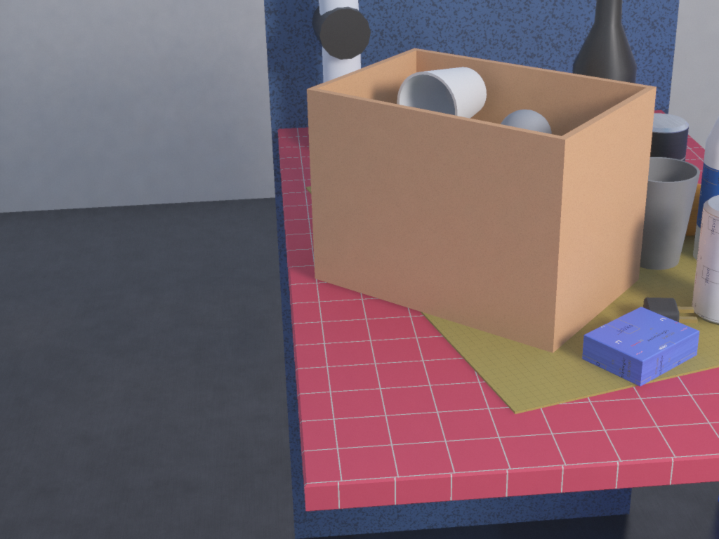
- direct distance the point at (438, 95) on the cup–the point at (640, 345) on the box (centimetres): 38.3
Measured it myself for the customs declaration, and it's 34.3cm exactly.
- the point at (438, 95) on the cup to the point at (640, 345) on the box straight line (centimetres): 34.3
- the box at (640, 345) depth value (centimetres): 95.8
